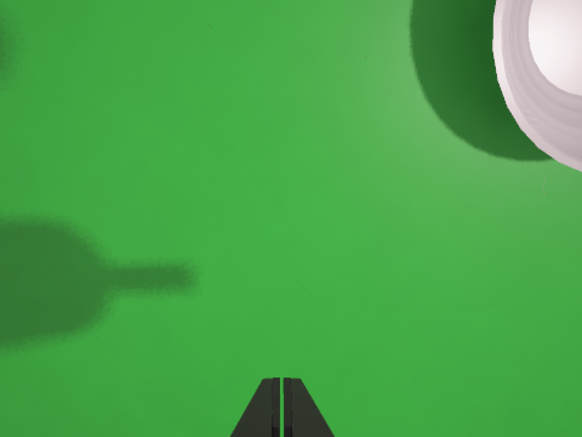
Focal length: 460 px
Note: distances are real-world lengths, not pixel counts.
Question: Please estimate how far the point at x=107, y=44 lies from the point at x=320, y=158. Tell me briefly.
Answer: Somewhere around 0.106 metres.

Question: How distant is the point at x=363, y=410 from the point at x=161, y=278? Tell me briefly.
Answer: Just about 0.139 metres.

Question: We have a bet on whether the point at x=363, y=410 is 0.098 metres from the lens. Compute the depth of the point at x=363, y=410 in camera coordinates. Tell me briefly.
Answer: 0.27 metres or so.

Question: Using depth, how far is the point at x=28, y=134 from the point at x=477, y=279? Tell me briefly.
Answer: They're about 0.231 metres apart.

